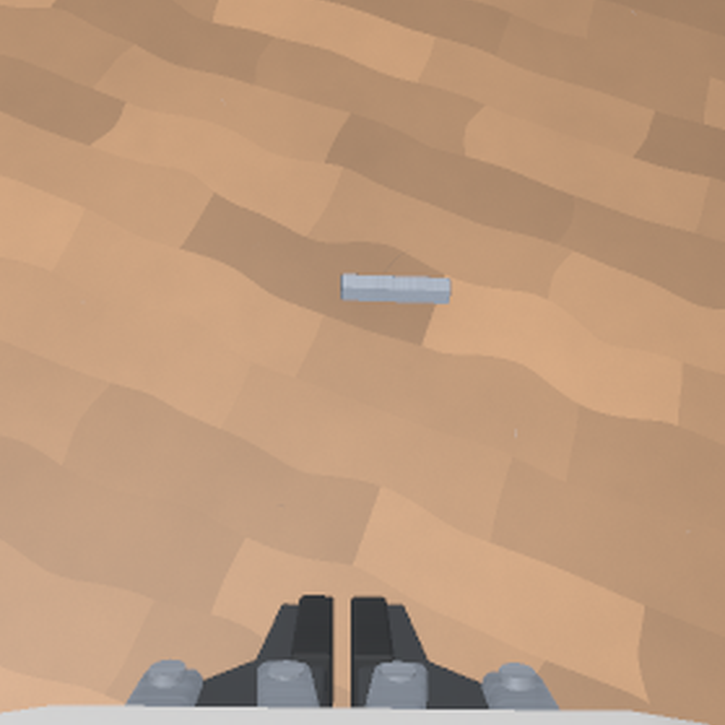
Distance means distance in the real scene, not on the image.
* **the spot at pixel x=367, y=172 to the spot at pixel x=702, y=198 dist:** 12.5 centimetres.
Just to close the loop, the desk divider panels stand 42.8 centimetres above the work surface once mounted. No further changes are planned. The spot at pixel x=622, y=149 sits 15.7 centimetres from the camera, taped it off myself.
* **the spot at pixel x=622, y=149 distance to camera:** 15.7 centimetres.
